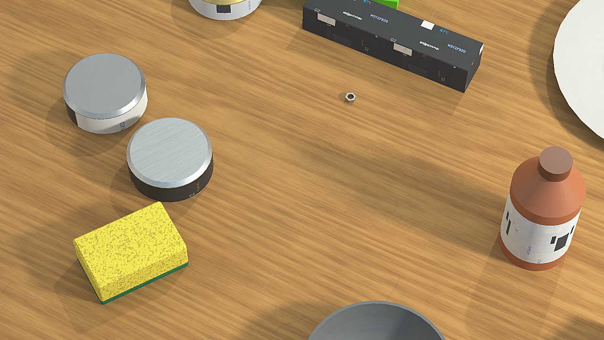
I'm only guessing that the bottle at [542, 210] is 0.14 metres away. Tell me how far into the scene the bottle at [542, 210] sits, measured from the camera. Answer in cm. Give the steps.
Actual size ≈ 6.7 cm
Edges: (507, 197), (578, 219)
Apparent size = sqrt((578 - 507)^2 + (219 - 197)^2) = 74 px
Focal length ≈ 1390 px
Distance = focal length * actual size / apparent size = 1390 * 6.7 / 74 = 125.9 cm
